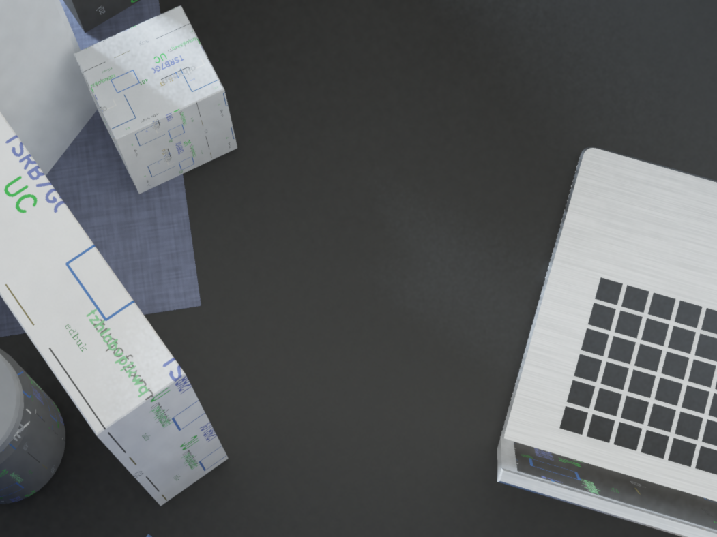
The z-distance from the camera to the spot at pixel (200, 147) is 1147 mm.
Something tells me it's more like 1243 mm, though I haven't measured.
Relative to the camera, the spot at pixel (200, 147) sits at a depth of 1147 mm.
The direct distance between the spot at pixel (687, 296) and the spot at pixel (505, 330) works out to 129 mm.
